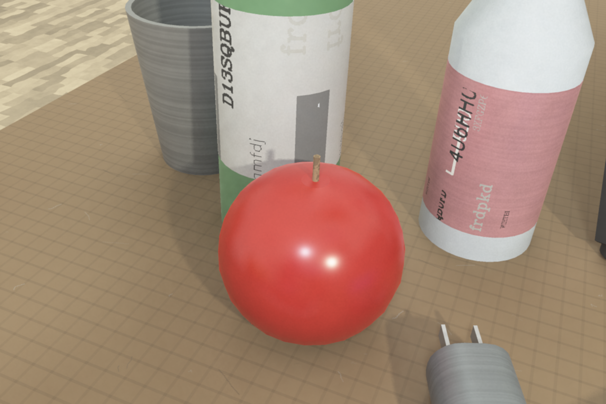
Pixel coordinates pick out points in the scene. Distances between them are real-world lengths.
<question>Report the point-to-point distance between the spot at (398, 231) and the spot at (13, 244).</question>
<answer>~7.4 inches</answer>
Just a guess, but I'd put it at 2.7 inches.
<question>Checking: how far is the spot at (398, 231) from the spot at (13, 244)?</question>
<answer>~7.4 inches</answer>
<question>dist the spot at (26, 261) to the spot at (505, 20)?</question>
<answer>~9.2 inches</answer>
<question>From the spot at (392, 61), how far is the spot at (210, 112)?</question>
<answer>~9 inches</answer>
